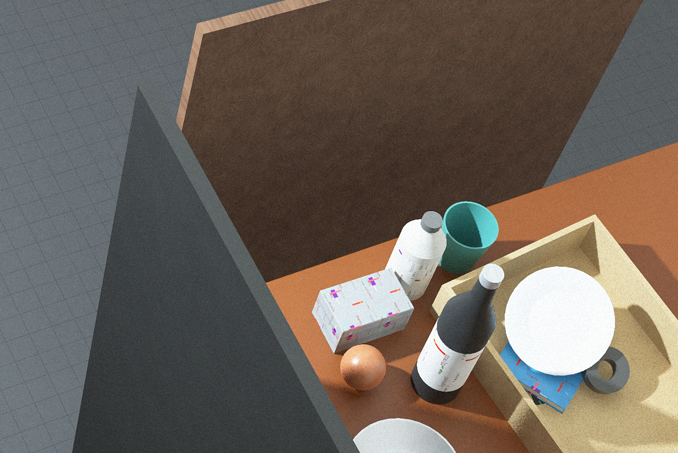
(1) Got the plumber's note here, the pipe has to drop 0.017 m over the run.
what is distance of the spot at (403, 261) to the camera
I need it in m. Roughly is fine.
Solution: Close to 2.5 m.
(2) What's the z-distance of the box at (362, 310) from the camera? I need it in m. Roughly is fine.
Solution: Around 2.4 m.
